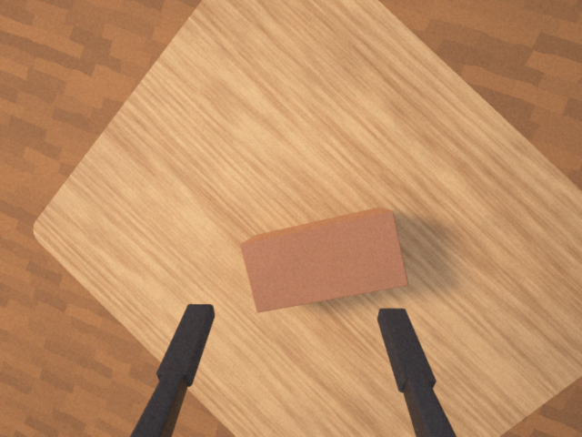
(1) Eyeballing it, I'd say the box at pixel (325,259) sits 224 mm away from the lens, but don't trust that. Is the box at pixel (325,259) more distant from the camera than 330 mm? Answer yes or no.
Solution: no
